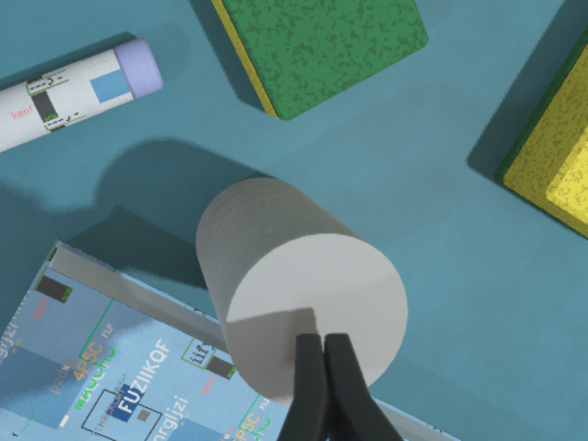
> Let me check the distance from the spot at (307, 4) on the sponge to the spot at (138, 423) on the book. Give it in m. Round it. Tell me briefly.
Just about 0.16m.
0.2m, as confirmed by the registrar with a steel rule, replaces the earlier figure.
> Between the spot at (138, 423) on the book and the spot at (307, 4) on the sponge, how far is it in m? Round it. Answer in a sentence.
You said it's 0.2m.
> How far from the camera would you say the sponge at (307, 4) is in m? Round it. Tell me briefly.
0.25m from the camera.
